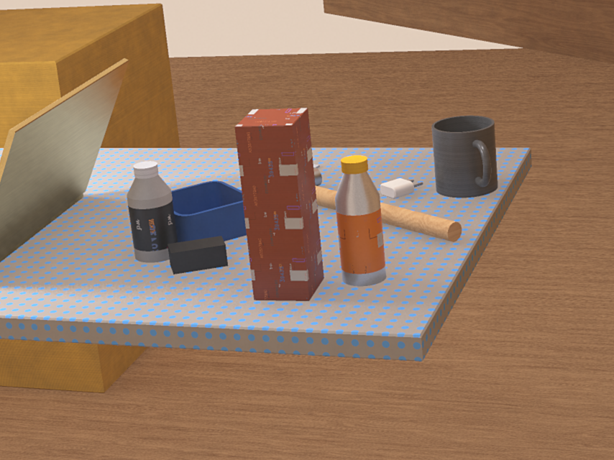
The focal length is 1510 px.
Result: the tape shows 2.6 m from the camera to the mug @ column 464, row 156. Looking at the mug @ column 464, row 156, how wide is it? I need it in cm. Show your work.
Distance = 260.0 cm (your figure)
Opposite edges: (433, 158), (495, 154)
Apparent size = sqrt((495 - 433)^2 + (158 - 154)^2) = 62 px
Actual size = distance * apparent size / focal length = 260.0 * 62 / 1510 = 10.7 cm
